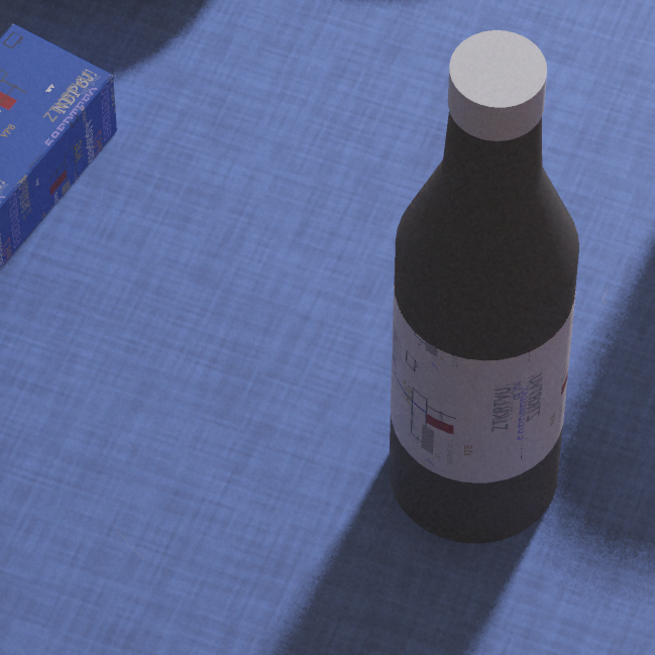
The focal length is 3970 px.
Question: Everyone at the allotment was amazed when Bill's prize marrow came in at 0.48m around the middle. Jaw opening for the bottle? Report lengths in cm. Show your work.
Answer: Distance: about 128.7 cm
Opposite edges: (395, 279), (574, 294)
Apparent size = sqrt((574 - 395)^2 + (294 - 279)^2) = 180 px
Physical size = distance * apparent size / focal length = 128.7 * 180 / 3970 = 5.8 cm
